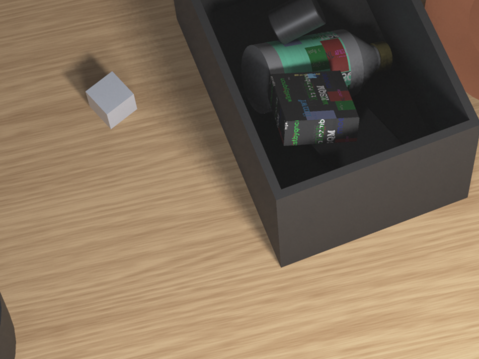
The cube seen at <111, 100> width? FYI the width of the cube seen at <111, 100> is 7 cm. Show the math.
True size = 7.0 cm (given)
No estimate is needed, so the answer is 7.0 cm.
